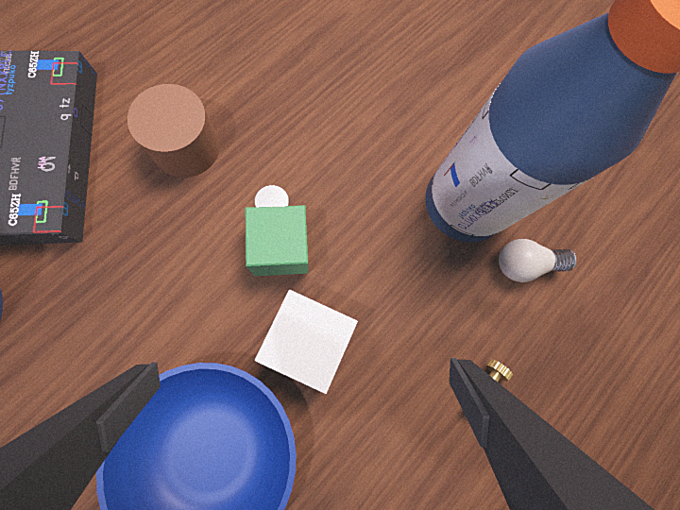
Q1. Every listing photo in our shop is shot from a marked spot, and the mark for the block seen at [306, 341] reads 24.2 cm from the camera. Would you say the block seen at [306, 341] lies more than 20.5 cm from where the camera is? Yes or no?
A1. yes

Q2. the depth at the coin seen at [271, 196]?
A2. 30.9 cm

